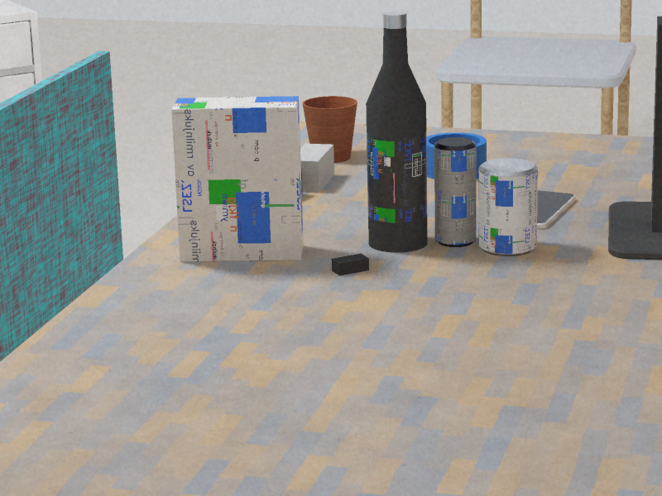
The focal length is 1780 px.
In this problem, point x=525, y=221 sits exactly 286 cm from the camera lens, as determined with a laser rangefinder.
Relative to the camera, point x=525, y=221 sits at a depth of 286 cm.
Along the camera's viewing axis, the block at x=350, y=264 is 281 cm out.
